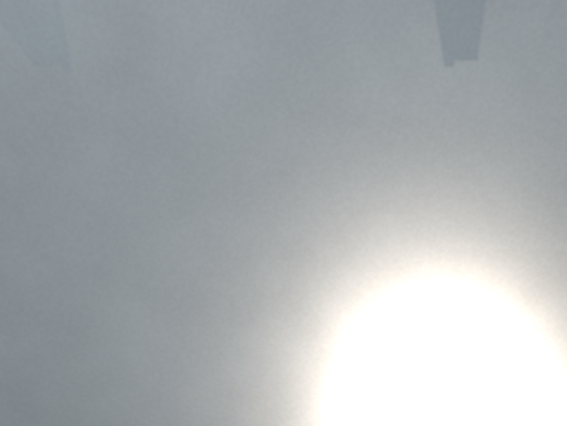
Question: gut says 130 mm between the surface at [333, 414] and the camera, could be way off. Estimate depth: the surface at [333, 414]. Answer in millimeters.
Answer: The camera is 177 mm from the surface at [333, 414].

